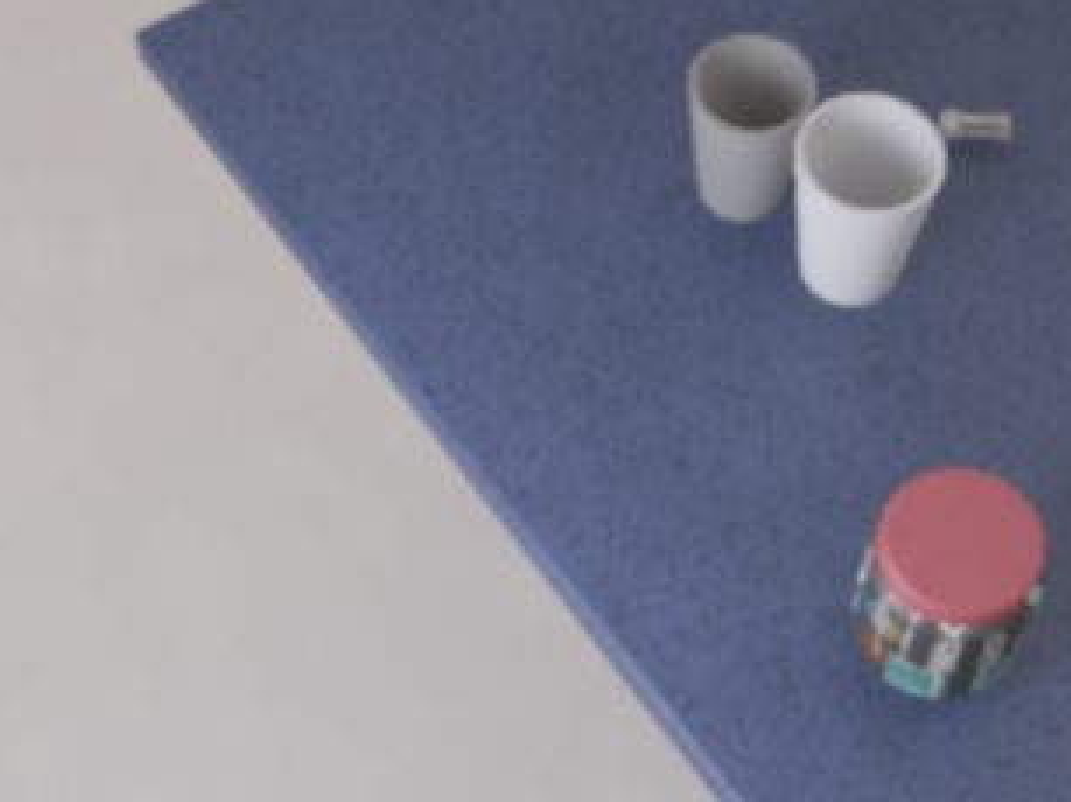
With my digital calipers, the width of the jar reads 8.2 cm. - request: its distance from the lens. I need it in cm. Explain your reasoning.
Real span ~ 8.2 cm (from the question)
Endpoints: (869, 556), (1032, 610)
Apparent span = sqrt((1032 - 869)**2 + (610 - 556)**2) = 172 px
Focal length ~ 2220 px
Depth = focal length * real span / apparent span = 2220 * 8.2 / 172 = 105.8 cm
